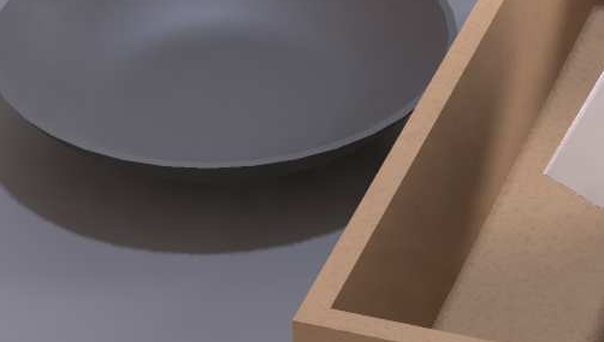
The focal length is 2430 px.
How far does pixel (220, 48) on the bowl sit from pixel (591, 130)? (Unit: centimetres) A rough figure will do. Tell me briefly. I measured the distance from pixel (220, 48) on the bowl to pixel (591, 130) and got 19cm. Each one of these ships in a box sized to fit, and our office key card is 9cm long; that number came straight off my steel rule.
No need to estimate: it's 19cm.
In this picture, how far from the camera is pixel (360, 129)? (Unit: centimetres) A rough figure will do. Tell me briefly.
It's 58cm away.
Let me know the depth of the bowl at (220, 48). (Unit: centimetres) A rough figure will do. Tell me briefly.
The camera is 62cm from the bowl at (220, 48).
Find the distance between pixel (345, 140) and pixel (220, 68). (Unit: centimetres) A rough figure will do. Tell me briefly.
It comes to 7cm.
